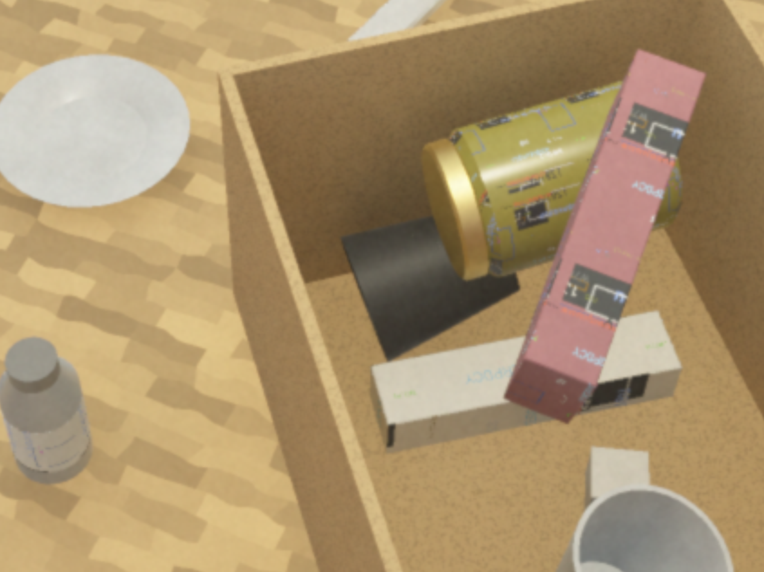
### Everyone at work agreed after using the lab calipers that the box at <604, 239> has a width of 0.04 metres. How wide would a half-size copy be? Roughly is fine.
0.02 metres.

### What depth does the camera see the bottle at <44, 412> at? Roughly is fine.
0.99 metres.

